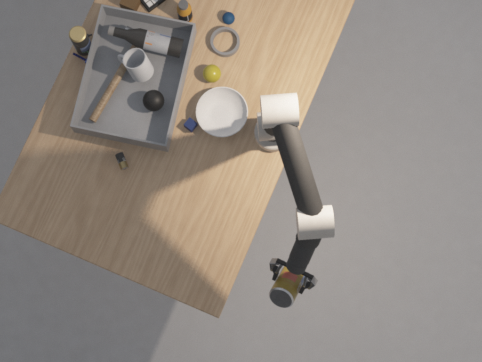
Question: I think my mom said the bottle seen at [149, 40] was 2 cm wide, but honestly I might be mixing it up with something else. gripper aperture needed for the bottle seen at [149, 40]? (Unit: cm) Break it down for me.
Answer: Depth ~ 291.6 cm
Endpoints: (142, 48), (147, 30)
Apparent span = sqrt((147 - 142)**2 + (48 - 30)**2) = 19 px
Focal length ~ 950 px
True span = depth * apparent span / focal length = 291.6 * 19 / 950 = 5.8 cm
